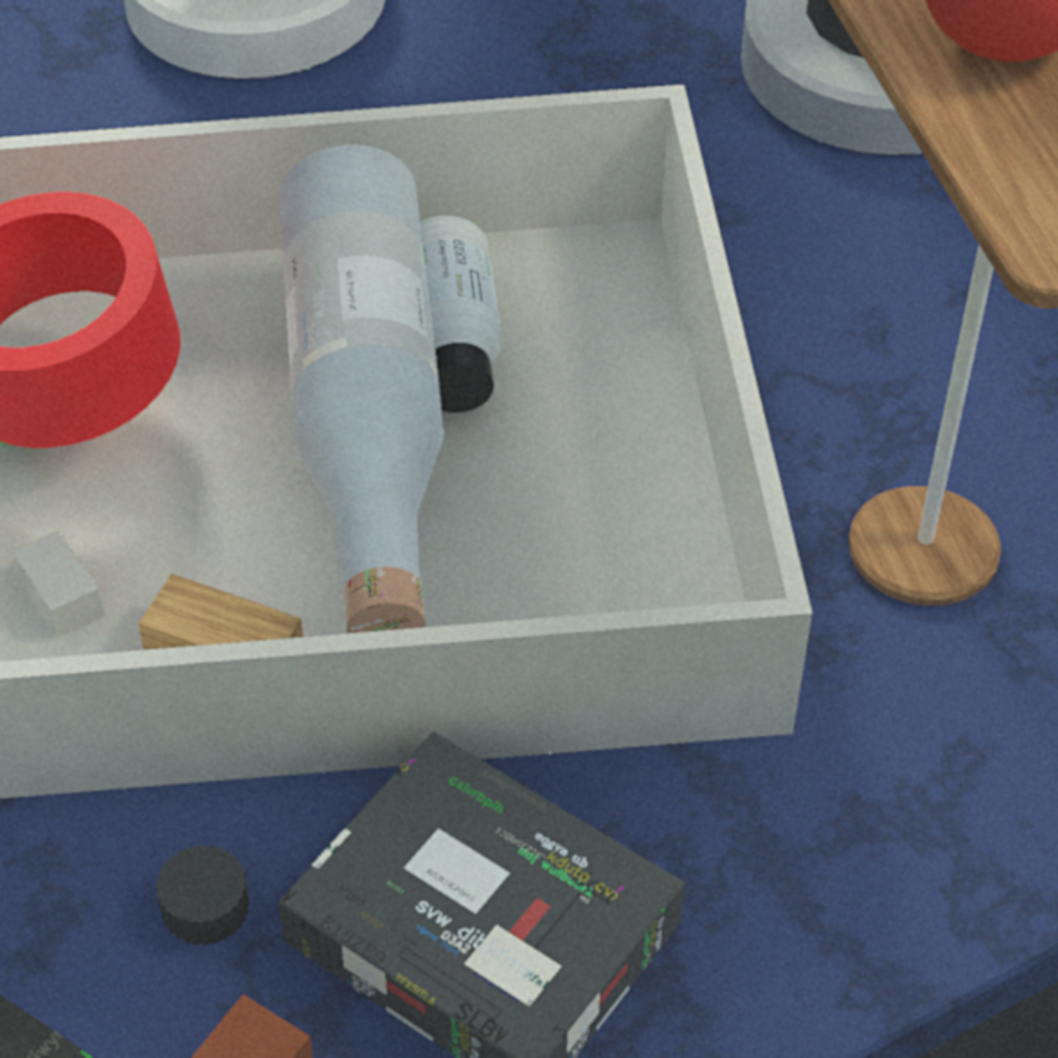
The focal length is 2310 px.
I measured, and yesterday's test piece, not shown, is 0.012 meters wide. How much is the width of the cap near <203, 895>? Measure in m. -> approximately 0.031 meters
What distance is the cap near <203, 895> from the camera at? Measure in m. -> approximately 0.834 meters
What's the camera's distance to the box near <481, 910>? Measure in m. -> approximately 0.812 meters
